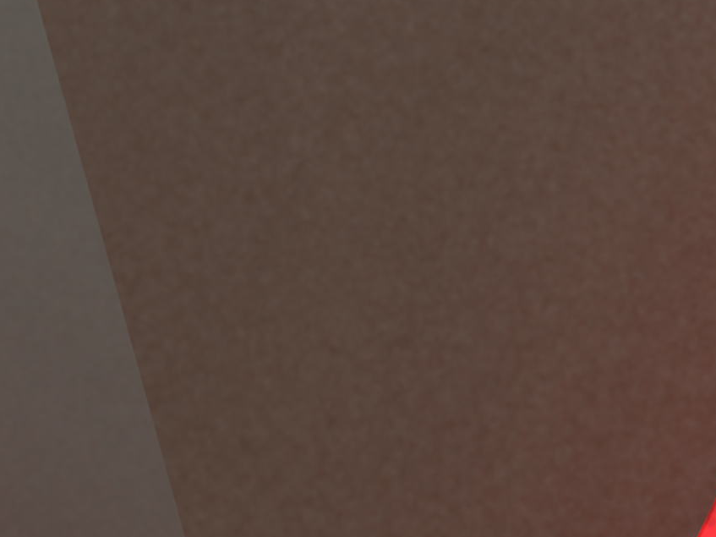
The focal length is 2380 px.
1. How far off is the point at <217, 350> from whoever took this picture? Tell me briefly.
The camera sees the point at <217, 350> at a depth of 206 mm.
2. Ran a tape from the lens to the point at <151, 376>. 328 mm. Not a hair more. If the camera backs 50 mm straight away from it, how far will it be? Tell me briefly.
It works out to 378 mm.
